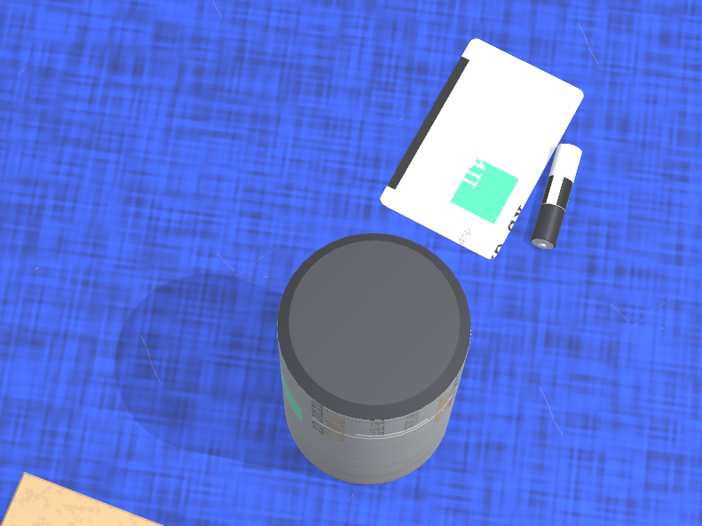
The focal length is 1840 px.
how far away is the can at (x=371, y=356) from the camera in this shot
Approximately 61.7 cm
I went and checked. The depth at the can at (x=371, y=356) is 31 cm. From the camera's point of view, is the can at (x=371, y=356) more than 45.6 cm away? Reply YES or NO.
NO
